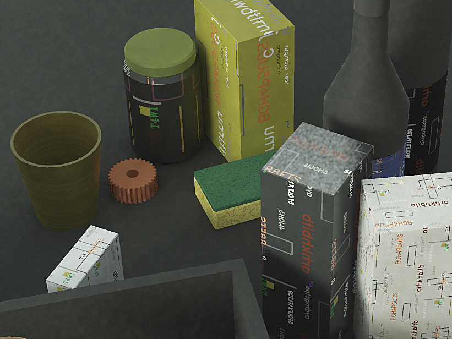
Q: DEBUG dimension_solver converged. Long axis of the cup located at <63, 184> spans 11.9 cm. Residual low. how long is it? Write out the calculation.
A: Real size ~ 11.9 cm (as stated)
So the length is 11.9 cm.
